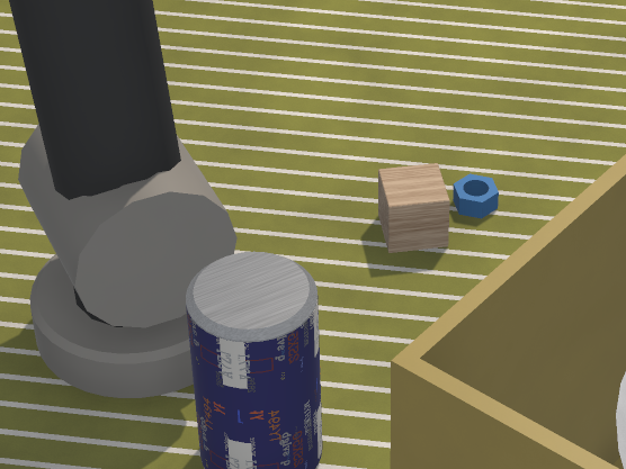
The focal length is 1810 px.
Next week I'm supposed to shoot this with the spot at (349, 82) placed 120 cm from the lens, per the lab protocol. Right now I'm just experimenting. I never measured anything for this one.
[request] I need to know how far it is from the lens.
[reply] 125.2 cm
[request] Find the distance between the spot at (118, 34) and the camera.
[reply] 89.4 cm
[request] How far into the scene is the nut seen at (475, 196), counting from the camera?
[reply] 113.4 cm
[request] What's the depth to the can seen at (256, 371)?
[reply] 90.2 cm
